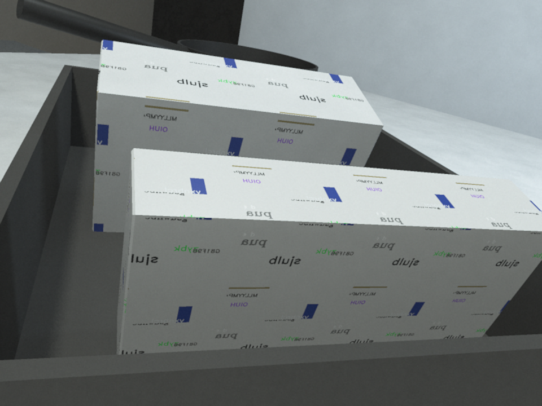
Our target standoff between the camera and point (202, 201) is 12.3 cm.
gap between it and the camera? 16.2 cm.
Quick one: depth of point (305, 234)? 17.1 cm.
